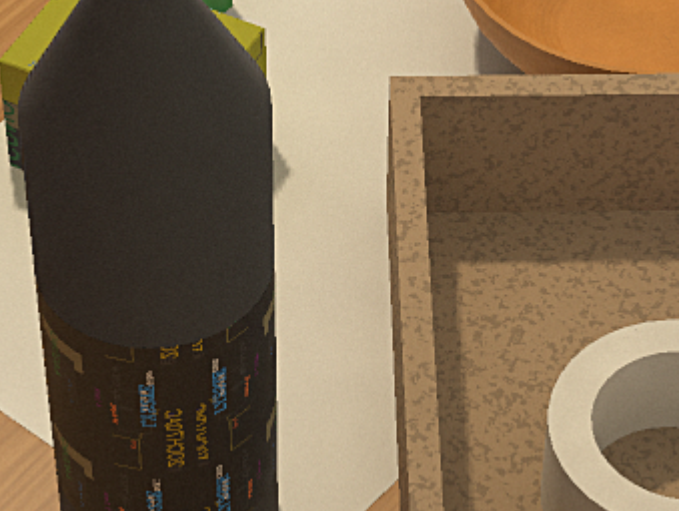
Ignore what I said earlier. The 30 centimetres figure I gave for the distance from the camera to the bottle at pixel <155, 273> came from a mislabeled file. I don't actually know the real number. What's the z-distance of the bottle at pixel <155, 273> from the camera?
97.1 centimetres.

